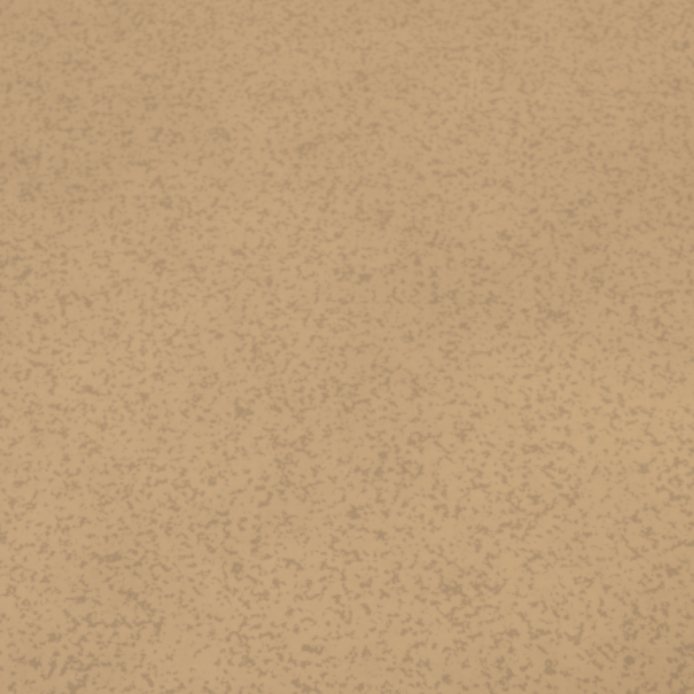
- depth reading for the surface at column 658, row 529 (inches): 7.6
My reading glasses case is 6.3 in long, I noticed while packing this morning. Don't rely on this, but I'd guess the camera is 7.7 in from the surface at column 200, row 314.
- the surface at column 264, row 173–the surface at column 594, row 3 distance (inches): 2.5
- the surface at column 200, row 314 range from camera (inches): 8.4
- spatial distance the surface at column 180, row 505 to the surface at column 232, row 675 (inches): 0.9
